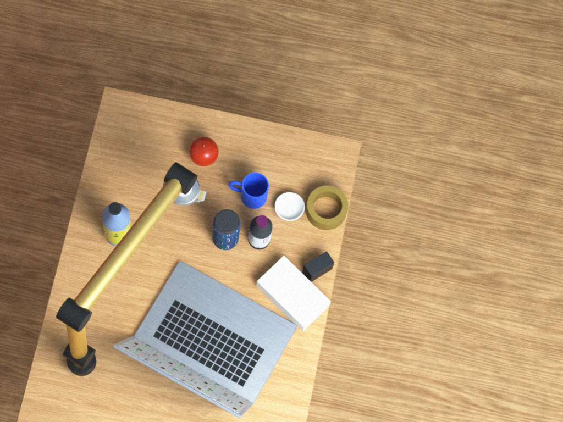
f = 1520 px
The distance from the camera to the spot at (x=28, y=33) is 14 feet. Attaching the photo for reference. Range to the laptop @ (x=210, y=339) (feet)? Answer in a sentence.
The depth is 11.2 feet.
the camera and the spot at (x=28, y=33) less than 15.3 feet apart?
yes
